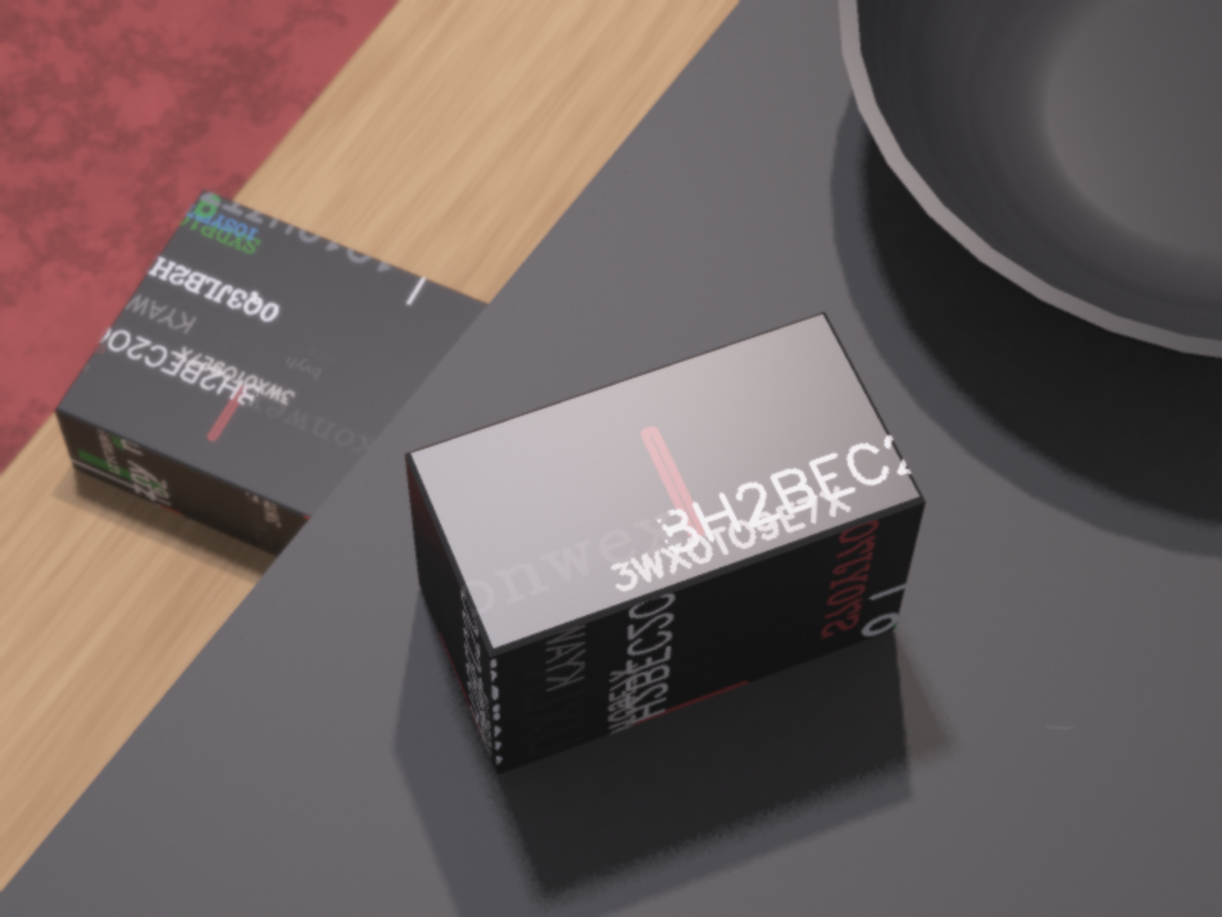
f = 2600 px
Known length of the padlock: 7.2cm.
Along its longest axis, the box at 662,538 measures 7.6cm.
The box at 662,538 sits 36.6cm from the camera.
